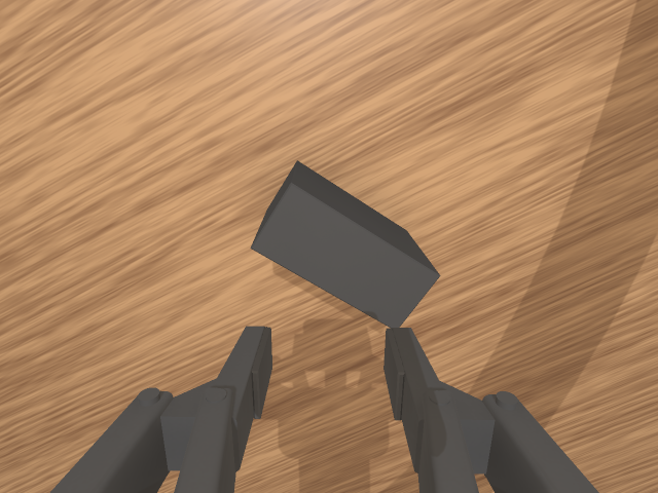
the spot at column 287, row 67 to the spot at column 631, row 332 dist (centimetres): 34
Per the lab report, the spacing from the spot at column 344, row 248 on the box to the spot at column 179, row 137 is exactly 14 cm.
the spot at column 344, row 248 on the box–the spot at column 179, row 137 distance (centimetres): 14
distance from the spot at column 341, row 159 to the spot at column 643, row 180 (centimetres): 21.3
